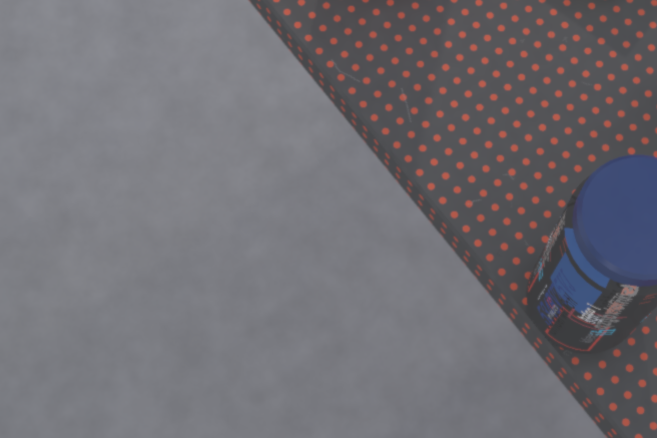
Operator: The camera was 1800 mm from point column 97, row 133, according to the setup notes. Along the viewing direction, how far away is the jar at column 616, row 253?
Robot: About 576 mm
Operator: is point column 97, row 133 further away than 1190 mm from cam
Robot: Yep
